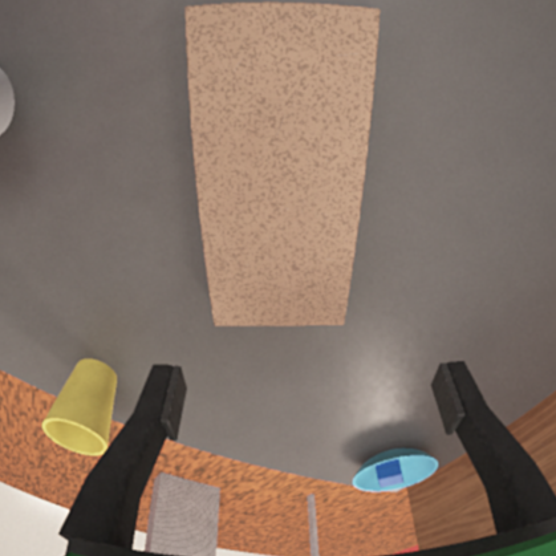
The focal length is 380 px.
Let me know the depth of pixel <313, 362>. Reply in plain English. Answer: The camera is separated from pixel <313, 362> by 0.349m.
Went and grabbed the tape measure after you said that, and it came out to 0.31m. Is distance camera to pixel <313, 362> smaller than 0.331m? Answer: Yes.
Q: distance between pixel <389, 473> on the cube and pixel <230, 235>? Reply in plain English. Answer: The Euclidean distance from pixel <389, 473> on the cube to pixel <230, 235> measures 0.35m.
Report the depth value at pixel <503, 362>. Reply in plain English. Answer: The z-distance from the camera to pixel <503, 362> is 0.322m.
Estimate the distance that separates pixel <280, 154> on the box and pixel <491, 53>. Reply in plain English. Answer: The 3D distance between pixel <280, 154> on the box and pixel <491, 53> comes to 0.134m.
